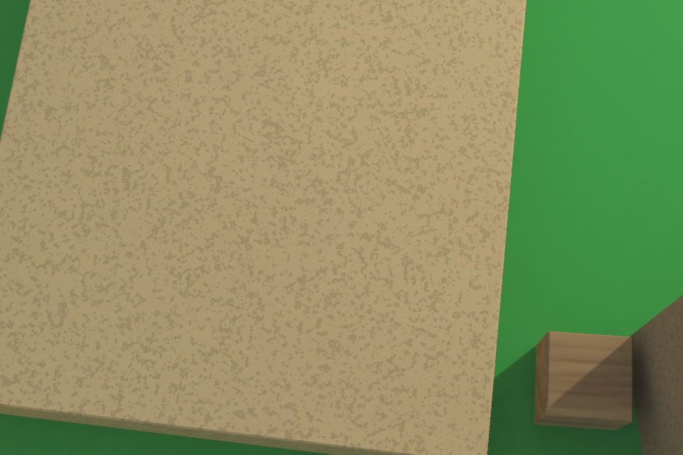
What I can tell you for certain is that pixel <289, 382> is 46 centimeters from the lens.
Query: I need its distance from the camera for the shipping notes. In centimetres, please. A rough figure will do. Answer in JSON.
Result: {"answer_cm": 46}
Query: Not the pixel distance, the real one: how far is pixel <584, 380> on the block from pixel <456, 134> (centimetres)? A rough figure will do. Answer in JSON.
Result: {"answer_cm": 12}
